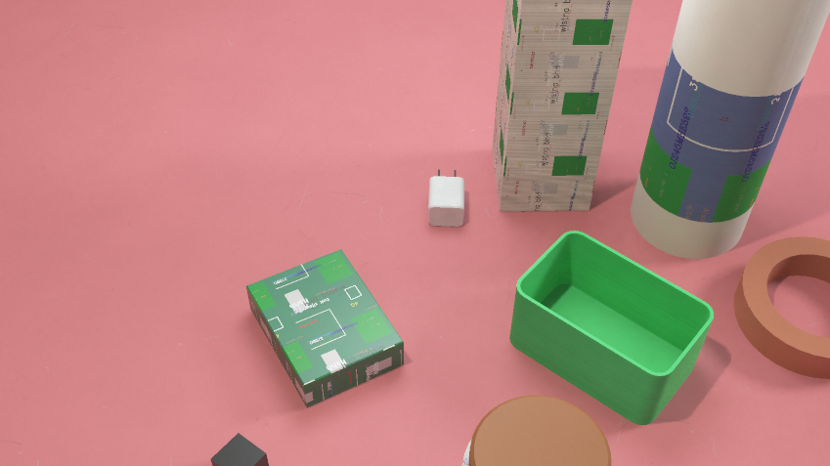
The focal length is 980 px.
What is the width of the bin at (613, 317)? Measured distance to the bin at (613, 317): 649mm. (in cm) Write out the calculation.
Depth = 64.9 cm (from the question)
Edges: (526, 271), (688, 375)
Apparent size = sqrt((688 - 526)^2 + (375 - 271)^2) = 193 px
Physical size = depth * apparent size / focal length = 64.9 * 193 / 980 = 12.8 cm
